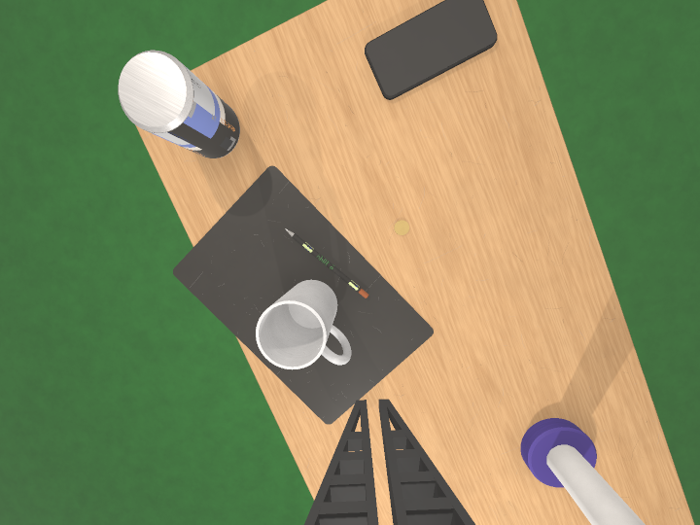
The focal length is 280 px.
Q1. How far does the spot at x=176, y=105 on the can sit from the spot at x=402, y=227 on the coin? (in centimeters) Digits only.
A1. 27.5

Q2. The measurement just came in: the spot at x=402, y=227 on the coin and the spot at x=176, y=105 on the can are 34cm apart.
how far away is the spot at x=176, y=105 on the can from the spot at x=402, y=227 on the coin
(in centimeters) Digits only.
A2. 34

